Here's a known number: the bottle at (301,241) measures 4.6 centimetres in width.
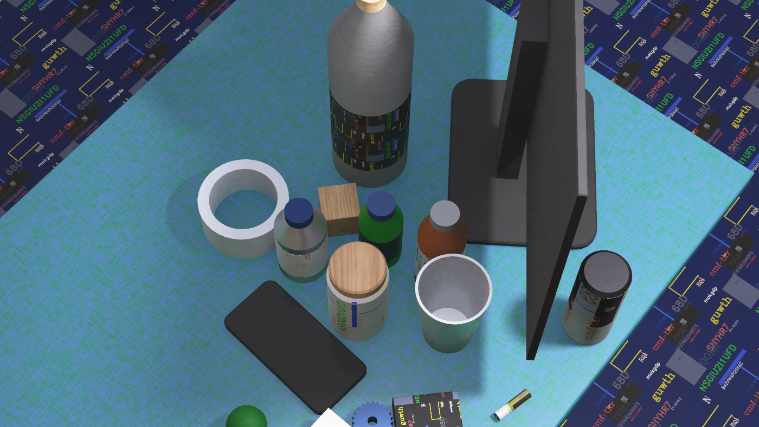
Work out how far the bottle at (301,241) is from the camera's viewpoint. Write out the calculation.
Actual size = 4.6 cm (from the question)
Endpoints: (275, 242), (327, 238)
Size in pixels = √((327 − 275)² + (242 − 238)²) = 52 px
Focal length ≈ 1260 px
Distance = focal length × actual size / size in pixels = 1260 × 4.6 / 52 = 111.5 cm
